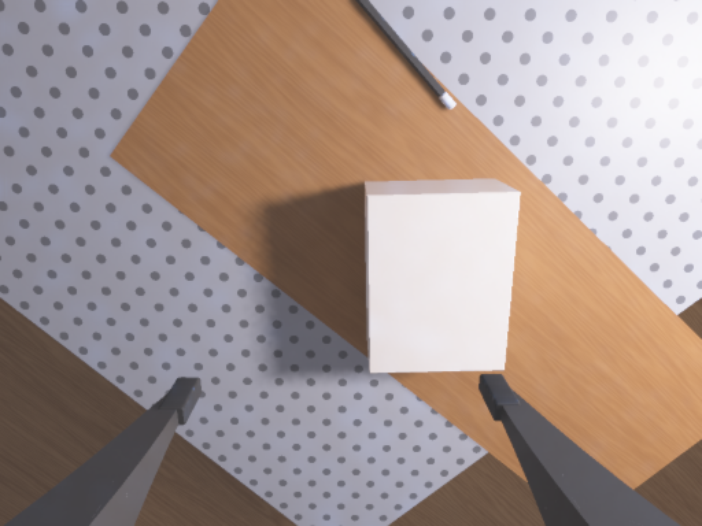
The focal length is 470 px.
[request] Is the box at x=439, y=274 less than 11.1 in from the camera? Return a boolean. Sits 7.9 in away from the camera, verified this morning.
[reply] True
